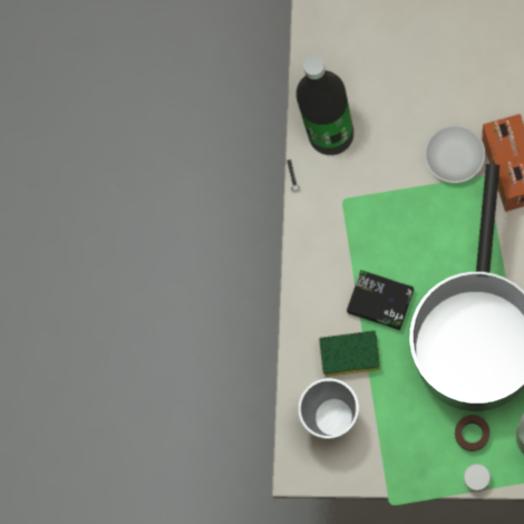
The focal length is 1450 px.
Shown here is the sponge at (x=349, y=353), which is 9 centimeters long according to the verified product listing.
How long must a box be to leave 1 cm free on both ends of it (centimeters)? 11 cm
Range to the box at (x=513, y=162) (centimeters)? 237 cm
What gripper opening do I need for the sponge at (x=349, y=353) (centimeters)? 6 cm
